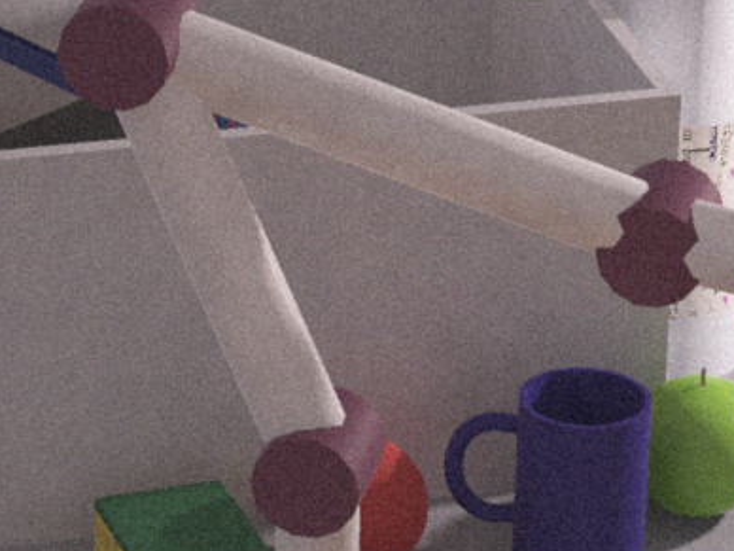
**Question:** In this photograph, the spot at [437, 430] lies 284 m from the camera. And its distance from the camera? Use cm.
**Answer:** Roughly 284 cm. The 284 m figure must have the wrong number or unit.

